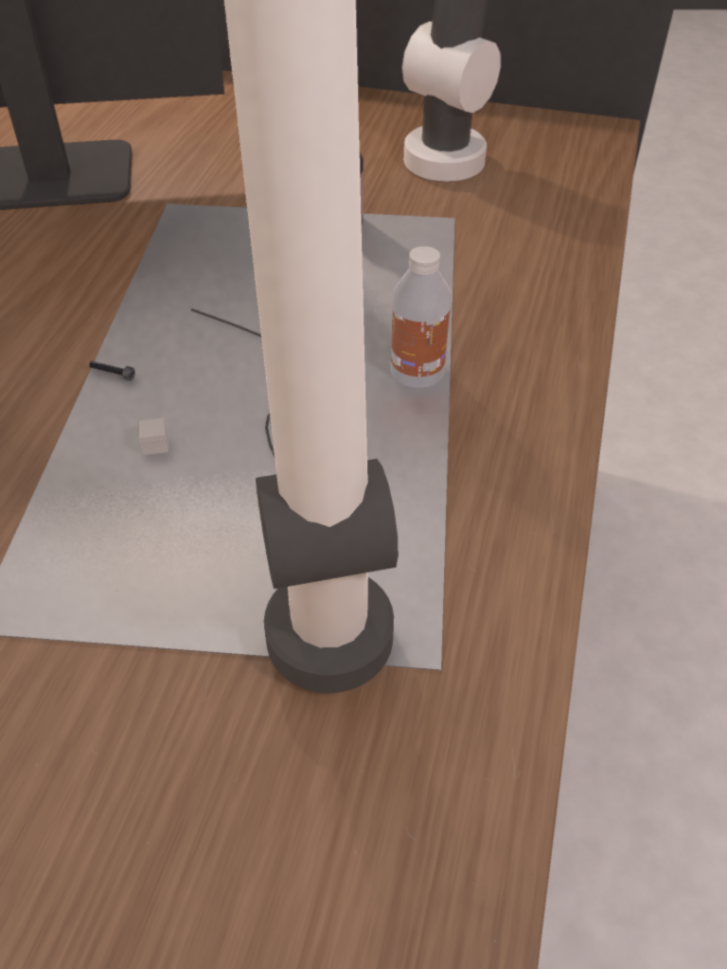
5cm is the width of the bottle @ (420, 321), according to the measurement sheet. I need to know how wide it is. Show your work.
Real size = 5.0 cm, as given
No estimate is needed, so the answer is 5.0 cm.
